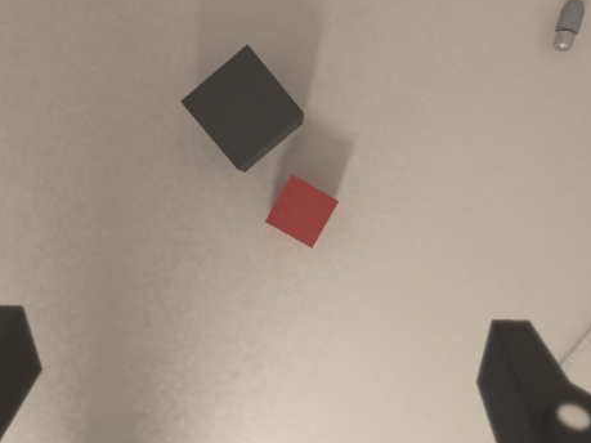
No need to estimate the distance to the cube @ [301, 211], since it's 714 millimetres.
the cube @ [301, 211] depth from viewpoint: 714 millimetres.
